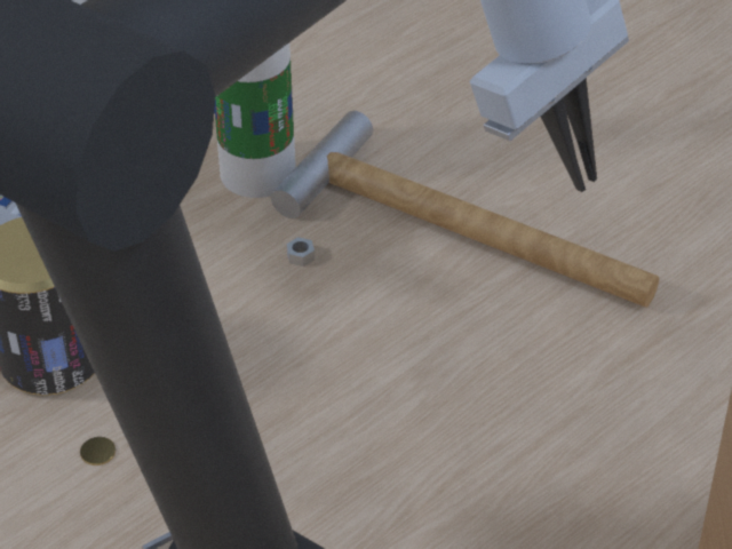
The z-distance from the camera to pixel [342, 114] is 57.3 inches.
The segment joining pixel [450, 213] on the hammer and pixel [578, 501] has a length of 10.6 inches.
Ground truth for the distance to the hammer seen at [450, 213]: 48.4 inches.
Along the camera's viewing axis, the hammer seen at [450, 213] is 48.4 inches out.
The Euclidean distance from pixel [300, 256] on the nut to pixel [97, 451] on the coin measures 8.1 inches.
